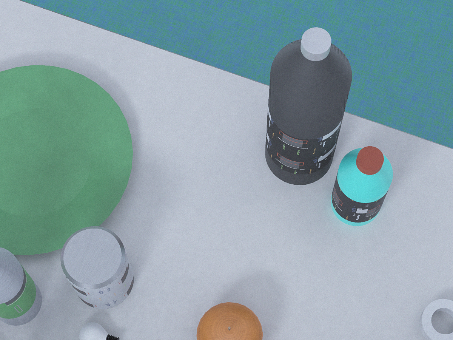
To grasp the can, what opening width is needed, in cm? 7.1 centimetres.
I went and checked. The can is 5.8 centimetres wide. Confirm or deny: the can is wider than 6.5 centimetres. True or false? False.
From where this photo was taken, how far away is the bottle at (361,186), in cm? 96.2 centimetres.
